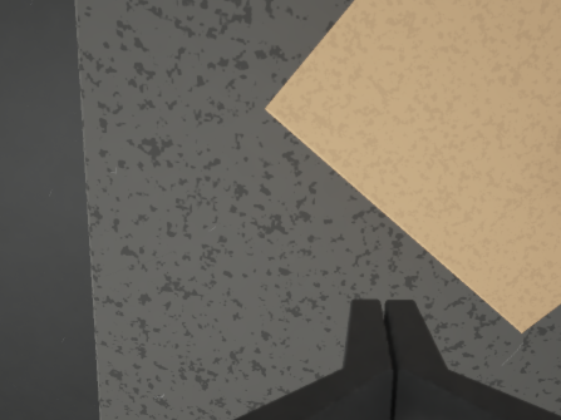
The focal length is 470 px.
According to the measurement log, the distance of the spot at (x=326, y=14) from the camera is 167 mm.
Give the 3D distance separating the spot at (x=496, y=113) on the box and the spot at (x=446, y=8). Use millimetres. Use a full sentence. A straight line from the spot at (x=496, y=113) on the box to the spot at (x=446, y=8) would be 30 mm long.
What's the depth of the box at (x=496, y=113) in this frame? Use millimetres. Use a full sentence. Seen from the camera, the box at (x=496, y=113) lies at a depth of 117 mm.
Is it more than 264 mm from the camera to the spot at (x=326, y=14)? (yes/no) no
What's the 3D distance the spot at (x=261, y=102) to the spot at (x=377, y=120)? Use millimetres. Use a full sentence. The 3D distance between the spot at (x=261, y=102) and the spot at (x=377, y=120) comes to 70 mm.
